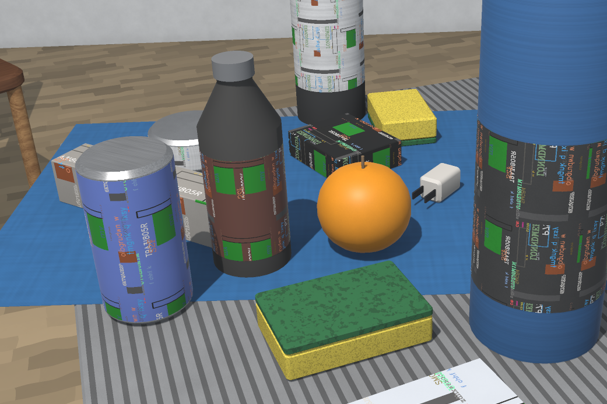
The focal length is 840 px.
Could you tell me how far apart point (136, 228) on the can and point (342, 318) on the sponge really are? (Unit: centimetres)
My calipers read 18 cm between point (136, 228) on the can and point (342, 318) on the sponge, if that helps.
18
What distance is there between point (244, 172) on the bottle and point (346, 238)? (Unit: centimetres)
11.7
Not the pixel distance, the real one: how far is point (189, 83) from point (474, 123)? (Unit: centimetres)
245.3
